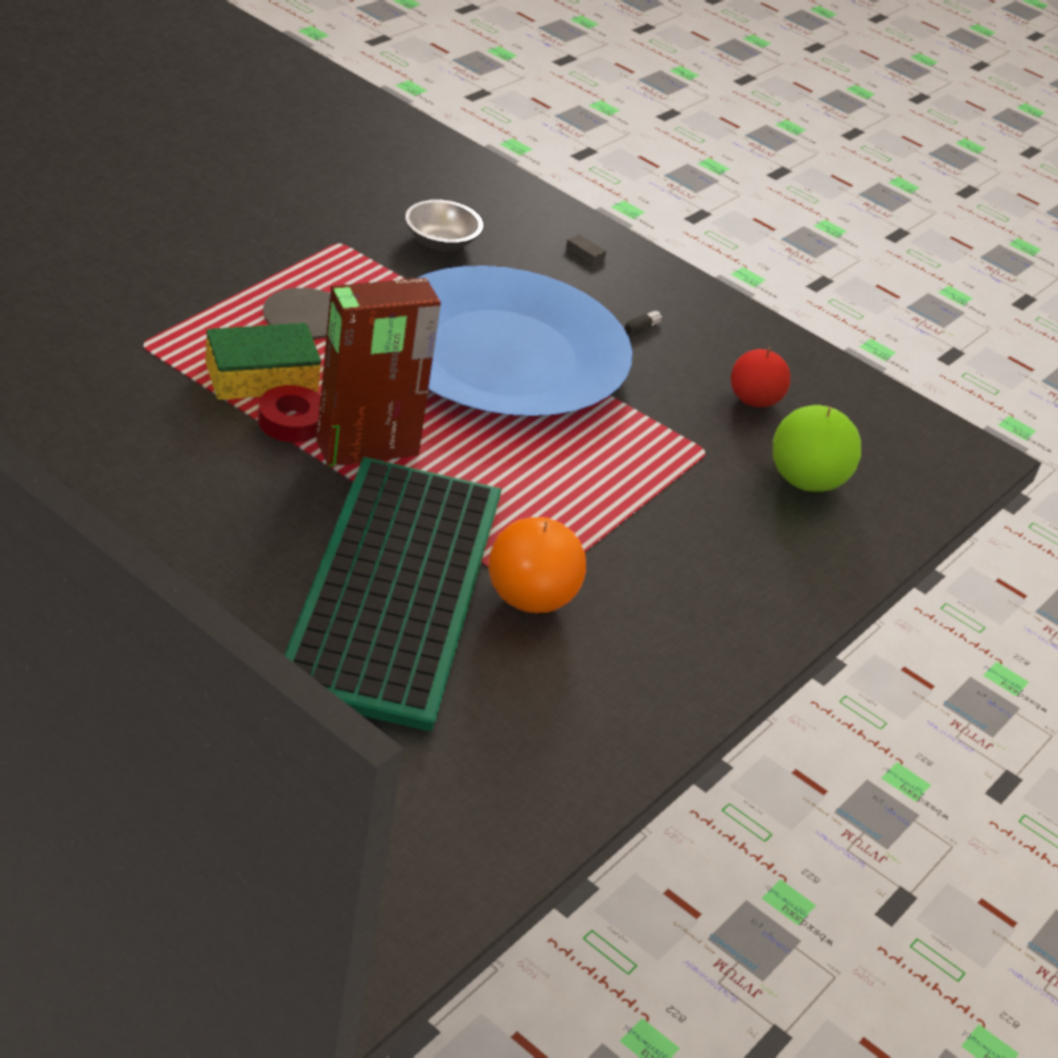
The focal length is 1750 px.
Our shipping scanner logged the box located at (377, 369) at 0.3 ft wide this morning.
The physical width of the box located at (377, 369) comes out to 0.3 ft.
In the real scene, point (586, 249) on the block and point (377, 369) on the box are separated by 1.5 ft, point to point.
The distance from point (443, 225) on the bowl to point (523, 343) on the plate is 0.7 ft.
